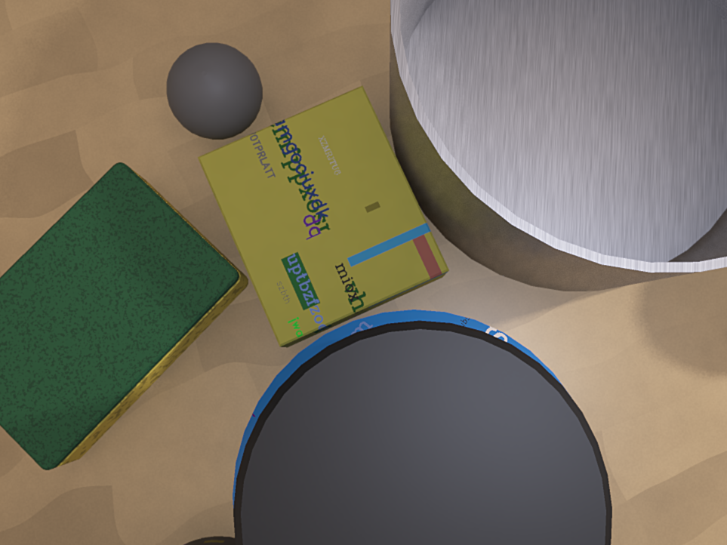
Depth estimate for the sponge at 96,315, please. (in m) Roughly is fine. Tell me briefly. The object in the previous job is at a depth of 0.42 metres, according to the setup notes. That's 0.28 metres.
